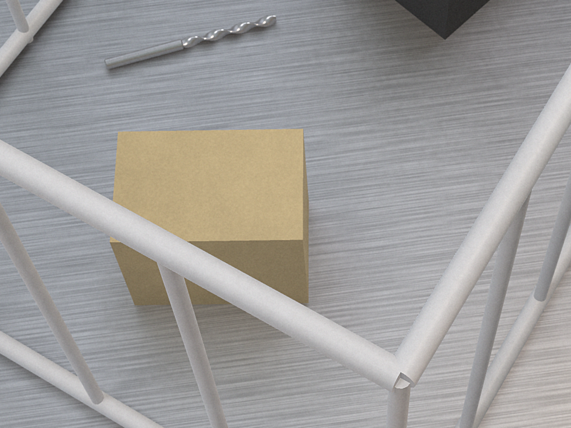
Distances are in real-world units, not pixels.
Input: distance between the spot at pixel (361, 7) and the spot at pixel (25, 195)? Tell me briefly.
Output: Approximately 12.5 cm.
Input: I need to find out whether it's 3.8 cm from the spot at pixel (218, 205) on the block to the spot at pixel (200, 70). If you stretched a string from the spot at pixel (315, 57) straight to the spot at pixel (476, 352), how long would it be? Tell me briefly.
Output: Close to 14.8 cm.
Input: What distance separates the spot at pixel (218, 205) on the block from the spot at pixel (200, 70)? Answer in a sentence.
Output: The distance is about 8.4 cm.
